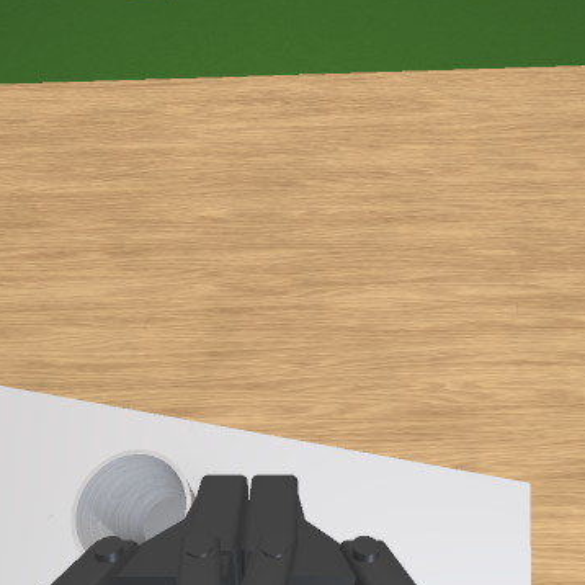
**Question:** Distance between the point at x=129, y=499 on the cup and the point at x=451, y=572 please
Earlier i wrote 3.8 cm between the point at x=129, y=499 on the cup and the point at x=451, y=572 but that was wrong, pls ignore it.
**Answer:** 24.8 cm.

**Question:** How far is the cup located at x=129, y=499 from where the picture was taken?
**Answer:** 36.2 cm.

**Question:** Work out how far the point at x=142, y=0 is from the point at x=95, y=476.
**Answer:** 232.3 cm.

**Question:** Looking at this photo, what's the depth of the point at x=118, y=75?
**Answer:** 195.5 cm.

